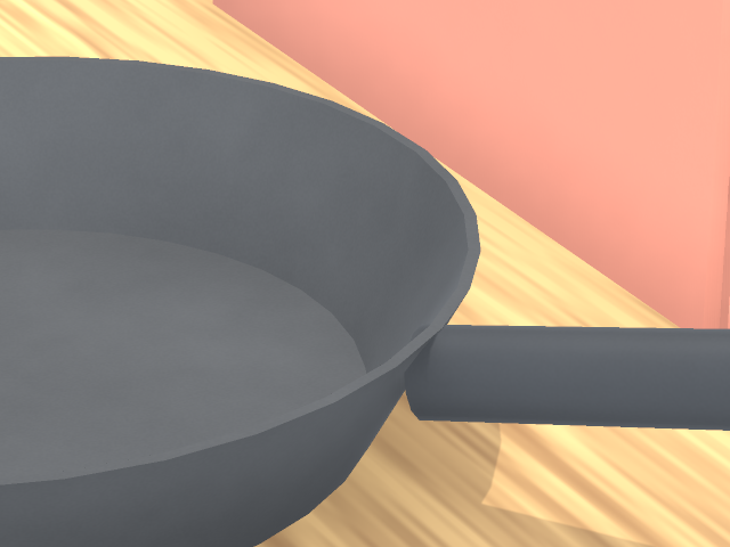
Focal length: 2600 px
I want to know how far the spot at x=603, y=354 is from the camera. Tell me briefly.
Its depth is about 554 mm.
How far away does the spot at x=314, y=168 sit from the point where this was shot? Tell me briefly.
The spot at x=314, y=168 sits about 694 mm away.
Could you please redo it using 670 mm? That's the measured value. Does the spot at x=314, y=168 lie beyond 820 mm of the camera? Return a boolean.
false
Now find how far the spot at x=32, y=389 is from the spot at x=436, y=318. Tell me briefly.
110 mm
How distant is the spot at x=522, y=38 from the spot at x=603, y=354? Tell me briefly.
176 mm
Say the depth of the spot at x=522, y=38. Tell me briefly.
It's 692 mm away.
